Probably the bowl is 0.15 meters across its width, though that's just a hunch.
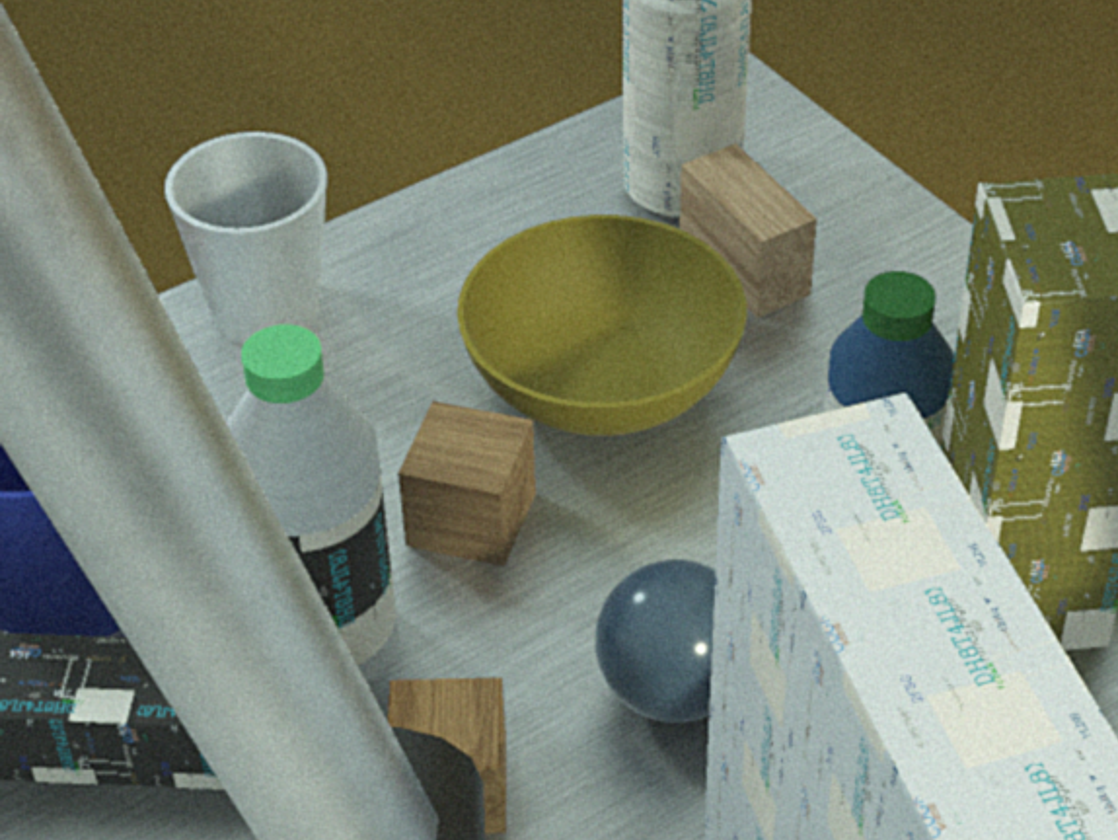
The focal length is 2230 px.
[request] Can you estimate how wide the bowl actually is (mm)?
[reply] I'd say 133 mm.
